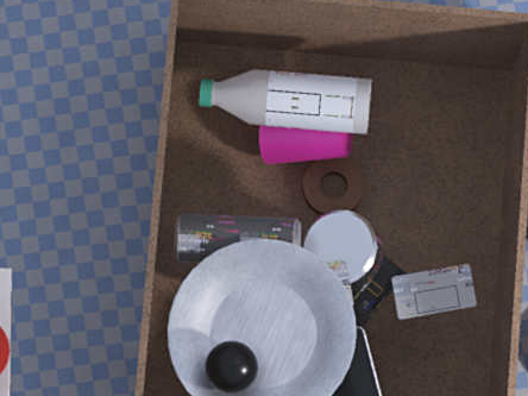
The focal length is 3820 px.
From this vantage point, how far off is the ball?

404 centimetres

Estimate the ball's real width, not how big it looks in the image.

6 centimetres

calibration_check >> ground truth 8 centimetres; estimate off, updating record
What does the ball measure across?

8 centimetres

